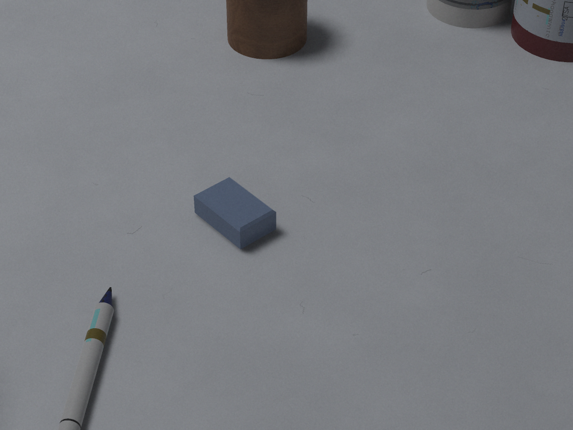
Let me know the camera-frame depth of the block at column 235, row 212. 64.2 centimeters.
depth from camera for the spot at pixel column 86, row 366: 56.4 centimeters or so.
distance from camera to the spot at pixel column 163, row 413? The spot at pixel column 163, row 413 sits about 55.5 centimeters away.
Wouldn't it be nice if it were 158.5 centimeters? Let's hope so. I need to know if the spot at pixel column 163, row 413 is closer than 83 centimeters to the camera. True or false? true
